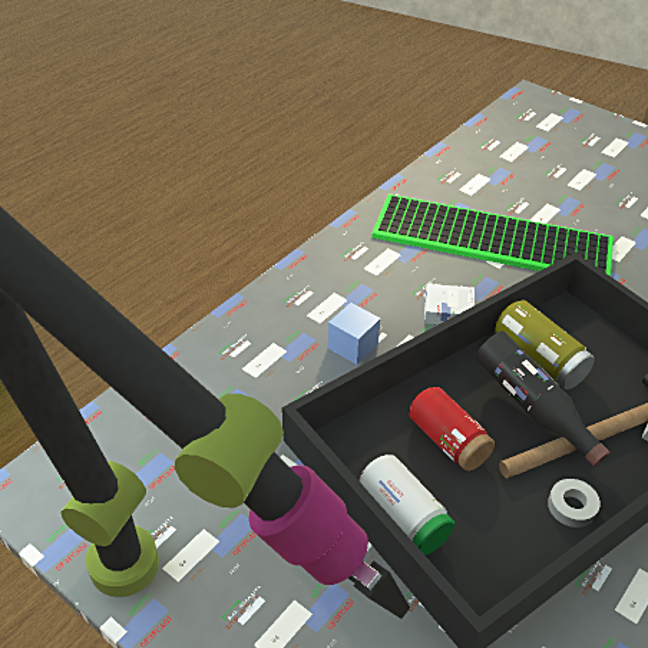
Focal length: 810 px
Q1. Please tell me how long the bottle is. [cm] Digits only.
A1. 23.1

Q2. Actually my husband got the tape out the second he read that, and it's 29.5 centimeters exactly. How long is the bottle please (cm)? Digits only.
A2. 29.5

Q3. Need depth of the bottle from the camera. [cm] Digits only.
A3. 147.5

